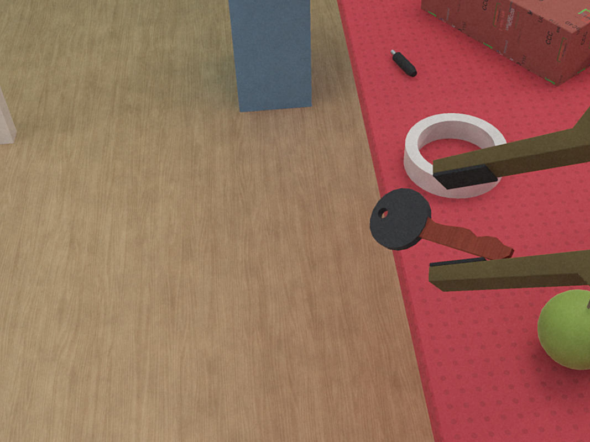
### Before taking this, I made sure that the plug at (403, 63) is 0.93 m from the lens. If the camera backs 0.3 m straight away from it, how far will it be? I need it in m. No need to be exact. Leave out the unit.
1.23

